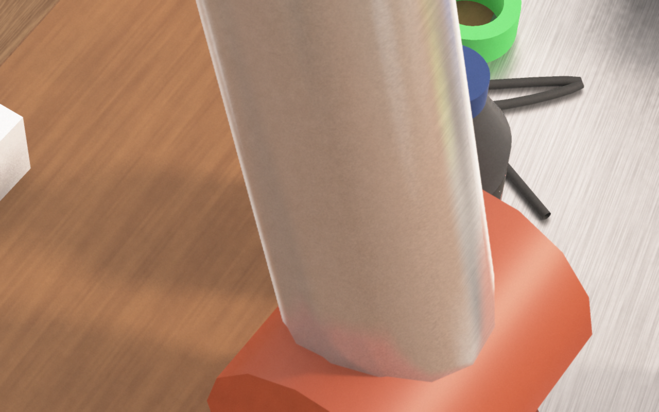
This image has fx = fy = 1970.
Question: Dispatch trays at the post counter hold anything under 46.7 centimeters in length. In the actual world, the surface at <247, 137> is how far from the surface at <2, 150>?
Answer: 28.8 centimeters.

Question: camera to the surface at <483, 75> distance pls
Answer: 76.7 centimeters.

